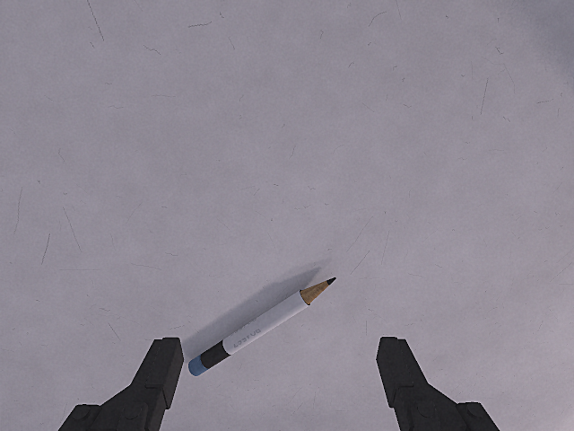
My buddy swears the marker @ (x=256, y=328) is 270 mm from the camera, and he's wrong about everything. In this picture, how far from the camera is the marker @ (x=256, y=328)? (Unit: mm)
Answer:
The marker @ (x=256, y=328) has a depth from the camera of 236 mm.
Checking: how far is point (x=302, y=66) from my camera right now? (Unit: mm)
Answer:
The depth at point (x=302, y=66) is 156 mm.
